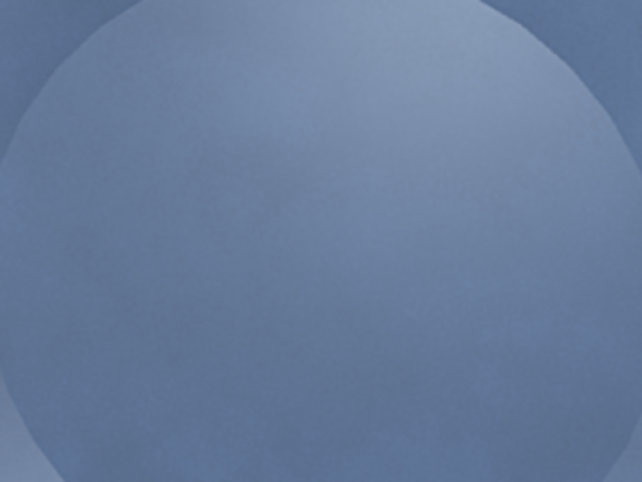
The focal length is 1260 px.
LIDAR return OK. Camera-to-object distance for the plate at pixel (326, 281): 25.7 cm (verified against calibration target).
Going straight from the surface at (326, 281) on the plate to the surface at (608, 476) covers 7.3 cm.
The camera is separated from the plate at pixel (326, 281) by 25.7 cm.
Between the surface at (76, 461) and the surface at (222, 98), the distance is 8.7 cm.
